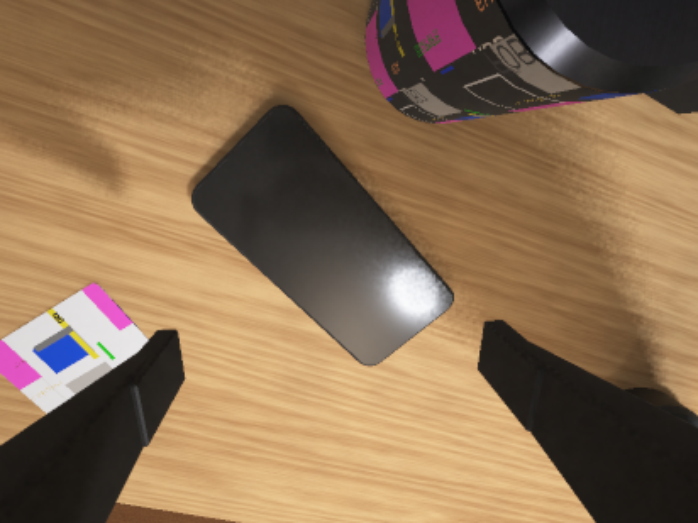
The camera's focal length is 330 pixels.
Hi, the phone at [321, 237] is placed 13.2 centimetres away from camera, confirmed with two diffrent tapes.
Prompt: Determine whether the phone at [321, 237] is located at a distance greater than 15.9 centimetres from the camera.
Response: Nope

